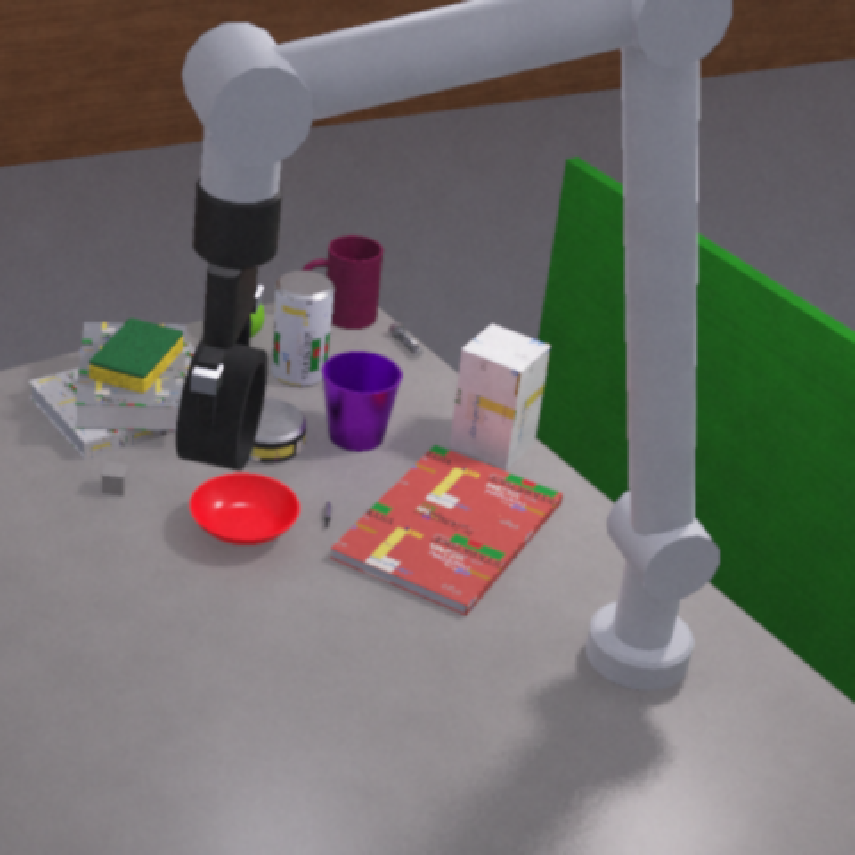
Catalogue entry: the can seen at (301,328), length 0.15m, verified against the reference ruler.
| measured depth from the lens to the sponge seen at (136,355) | 2.17m |
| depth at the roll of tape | 1.49m |
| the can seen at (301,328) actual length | 0.15m |
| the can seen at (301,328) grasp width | 0.07m |
